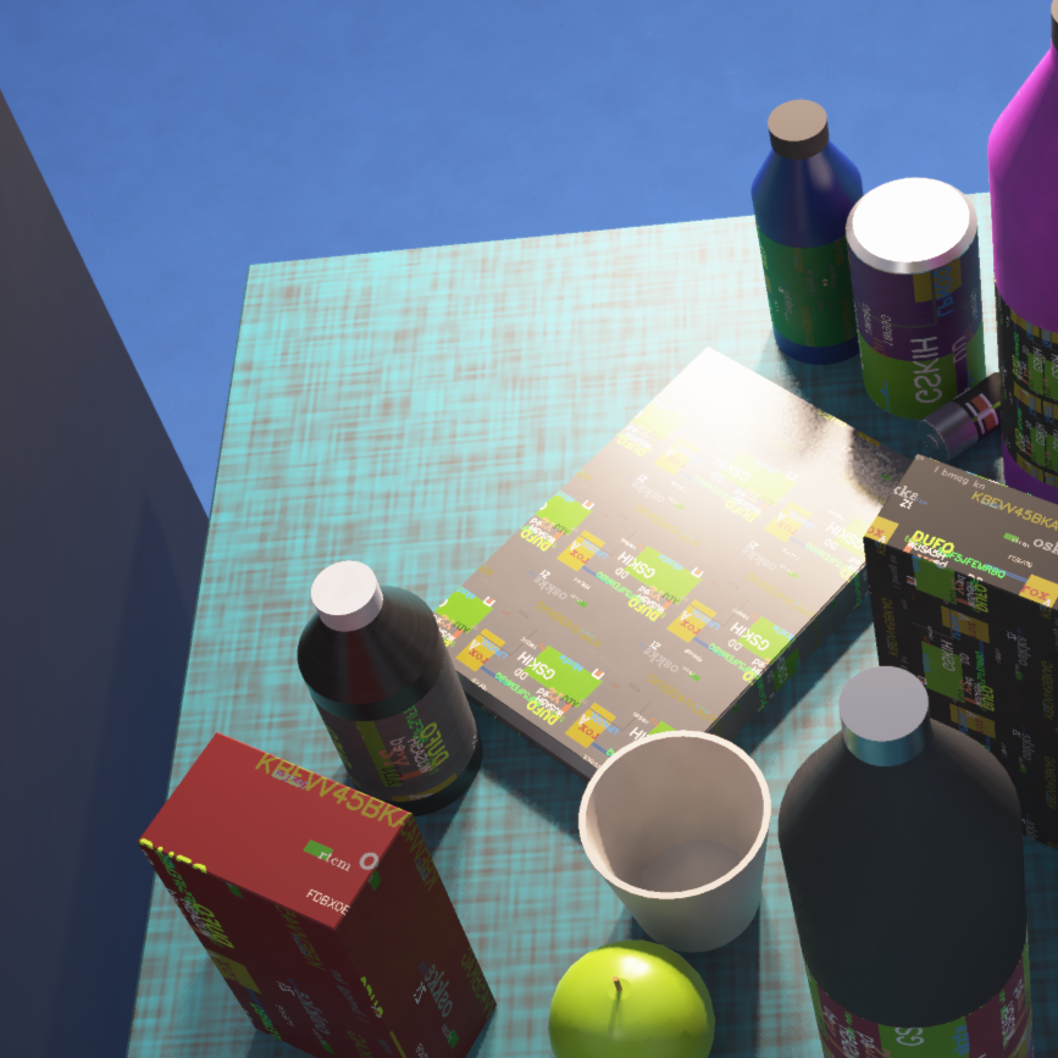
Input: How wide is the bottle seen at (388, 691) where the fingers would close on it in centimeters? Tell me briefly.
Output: Edge to edge, the bottle seen at (388, 691) spans 6.5 cm.
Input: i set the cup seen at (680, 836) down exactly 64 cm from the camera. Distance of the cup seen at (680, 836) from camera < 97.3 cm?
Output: yes
